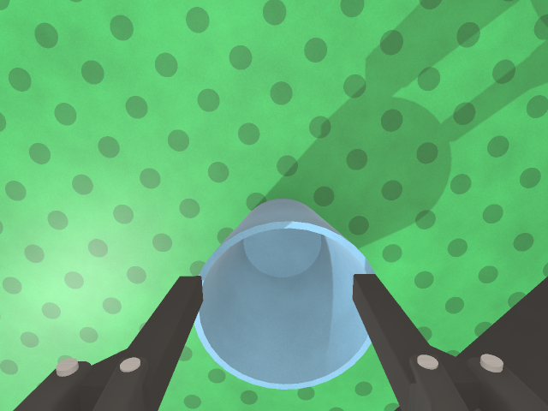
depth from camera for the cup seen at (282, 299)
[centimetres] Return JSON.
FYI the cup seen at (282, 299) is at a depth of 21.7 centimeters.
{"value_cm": 21.7}
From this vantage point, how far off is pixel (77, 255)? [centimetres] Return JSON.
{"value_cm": 23.8}
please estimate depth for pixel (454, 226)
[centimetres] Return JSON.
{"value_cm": 23.2}
